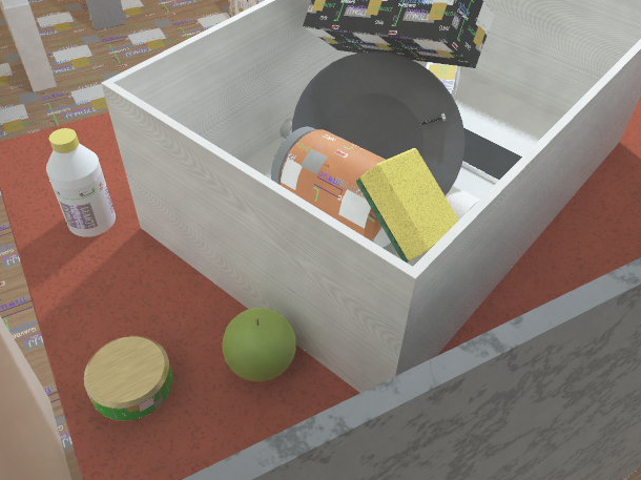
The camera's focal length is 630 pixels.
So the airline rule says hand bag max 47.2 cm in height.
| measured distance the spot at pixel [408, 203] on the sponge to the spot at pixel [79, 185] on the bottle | 41.2 cm. |
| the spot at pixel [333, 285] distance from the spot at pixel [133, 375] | 22.9 cm. |
